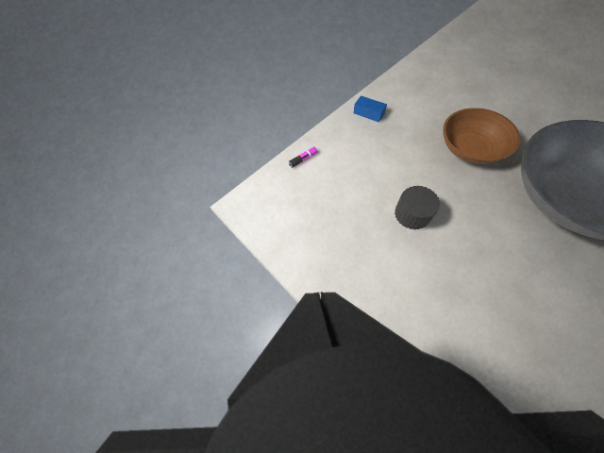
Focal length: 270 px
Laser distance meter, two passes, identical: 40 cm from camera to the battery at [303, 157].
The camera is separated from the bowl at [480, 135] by 39.6 cm.
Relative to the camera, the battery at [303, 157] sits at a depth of 40 cm.
